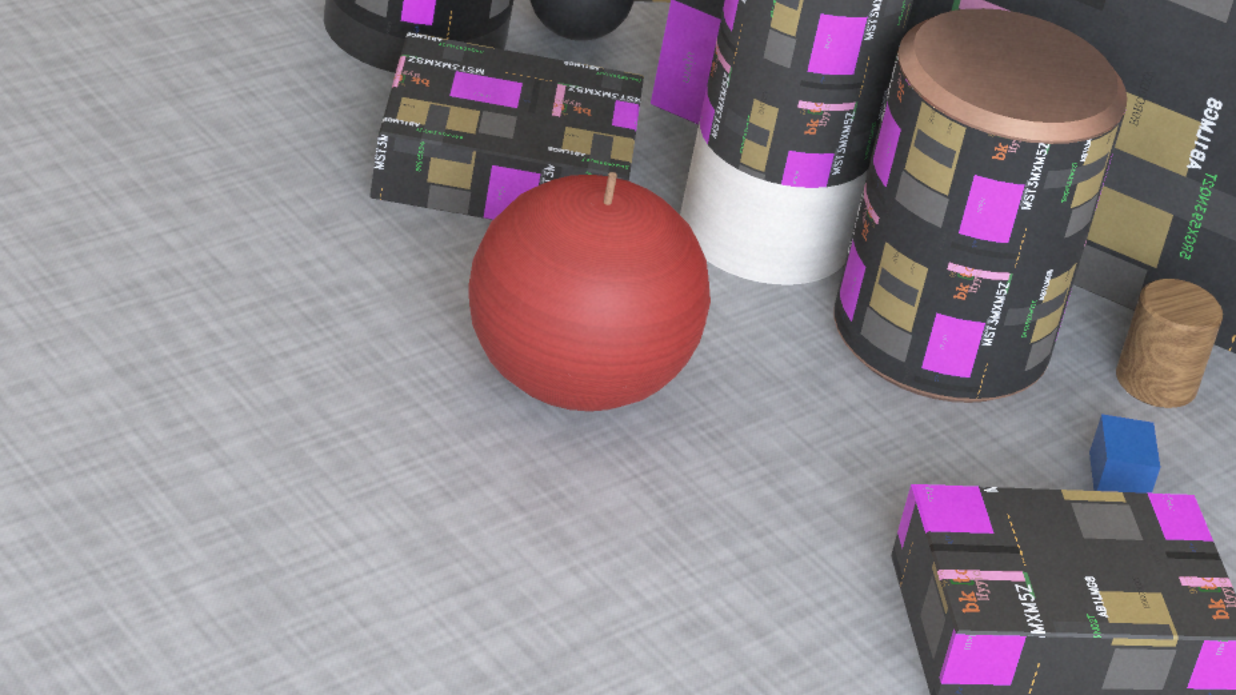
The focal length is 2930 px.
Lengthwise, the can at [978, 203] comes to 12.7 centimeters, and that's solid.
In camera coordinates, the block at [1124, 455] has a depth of 92.2 centimeters.
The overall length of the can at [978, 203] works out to 12.7 centimeters.
